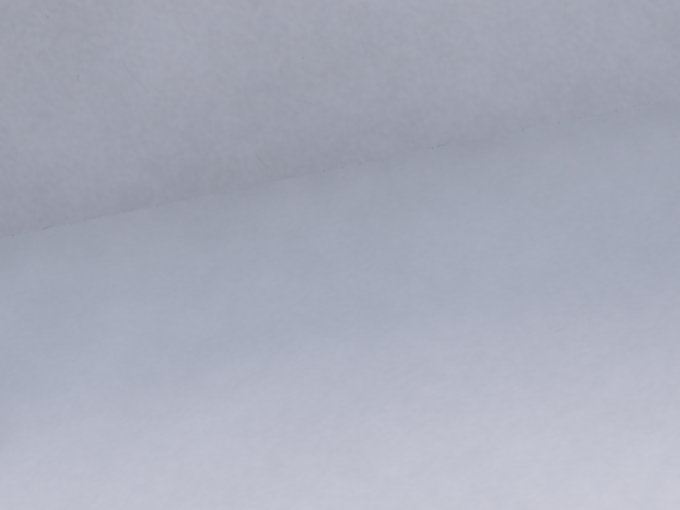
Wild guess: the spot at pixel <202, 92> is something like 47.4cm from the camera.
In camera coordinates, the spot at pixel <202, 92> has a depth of 39.1cm.
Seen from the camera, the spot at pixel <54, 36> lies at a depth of 39.4cm.
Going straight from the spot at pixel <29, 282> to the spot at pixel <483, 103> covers 5.8cm.
